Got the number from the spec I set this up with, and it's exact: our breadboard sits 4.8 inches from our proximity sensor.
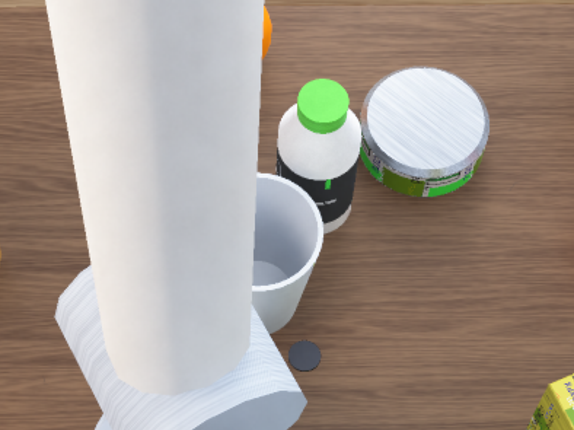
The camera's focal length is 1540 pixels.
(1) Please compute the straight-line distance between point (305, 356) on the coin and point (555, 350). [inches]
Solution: about 6.3 inches
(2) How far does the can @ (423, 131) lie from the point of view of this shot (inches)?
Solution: about 39.4 inches
